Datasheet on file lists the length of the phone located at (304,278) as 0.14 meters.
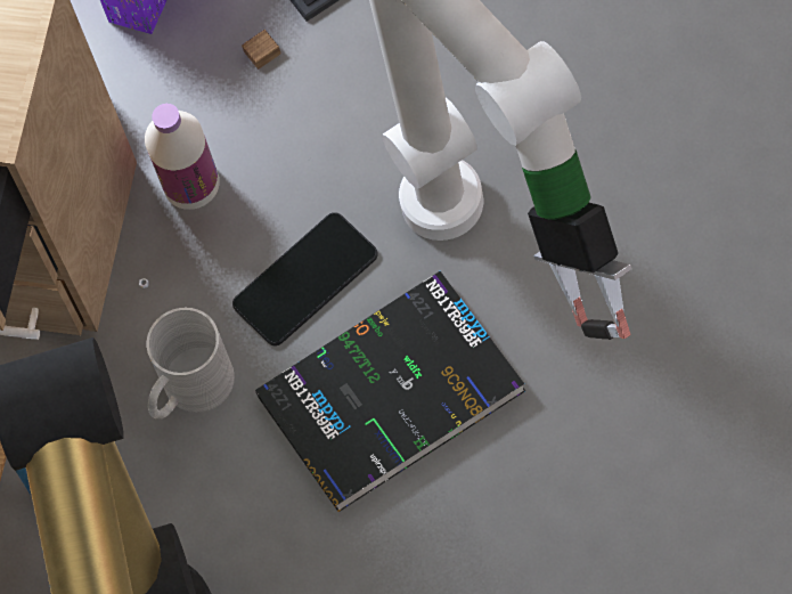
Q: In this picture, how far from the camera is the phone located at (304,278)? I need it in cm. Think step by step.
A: Real size ≈ 14.0 cm, as given
Endpoints: (251, 326), (357, 232)
Size in the image = √((357 - 251)² + (326 - 232)²) = 142 px
Focal length ≈ 3040 px
Depth = focal length × real size / size in the image = 3040 × 14.0 / 142 = 299.7 cm
